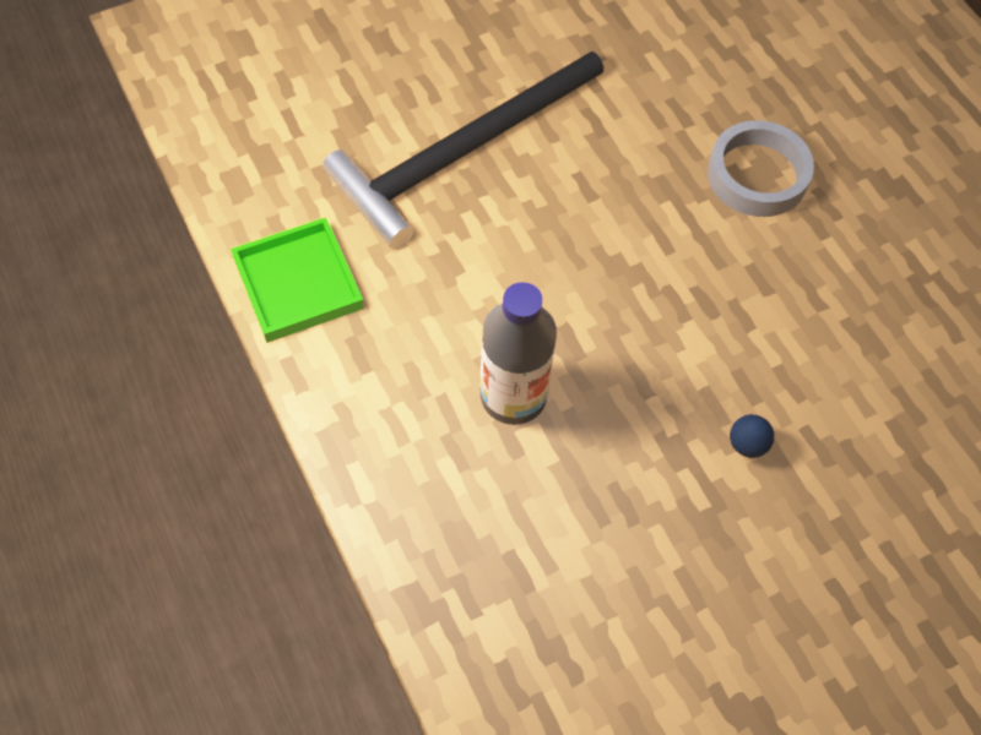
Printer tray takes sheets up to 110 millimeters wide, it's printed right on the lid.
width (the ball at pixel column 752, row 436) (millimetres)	36
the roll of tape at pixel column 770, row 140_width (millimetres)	94
